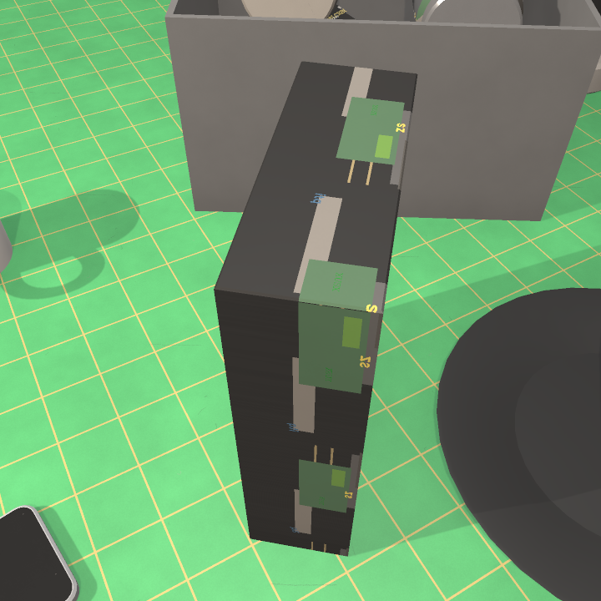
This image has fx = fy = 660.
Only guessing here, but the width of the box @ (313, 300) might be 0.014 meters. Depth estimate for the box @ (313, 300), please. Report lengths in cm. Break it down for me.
Physical size ≈ 5.7 cm
Edges: (213, 290), (383, 315)
Apparent size = √((383 − 213)² + (315 − 290)²) = 172 px
Distance from the camera = focal length × physical size ÷ apparent size = 660 × 5.7 ÷ 172 = 21.9 cm
